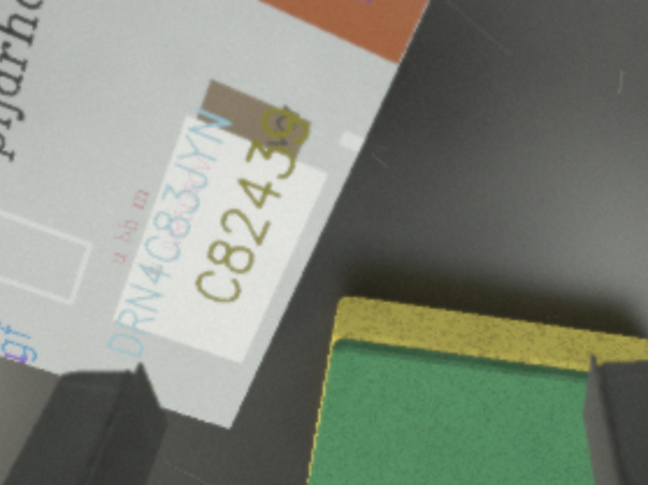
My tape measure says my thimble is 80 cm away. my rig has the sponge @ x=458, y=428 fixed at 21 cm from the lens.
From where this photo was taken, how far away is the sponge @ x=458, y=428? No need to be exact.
21 cm
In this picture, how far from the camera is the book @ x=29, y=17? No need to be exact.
16 cm
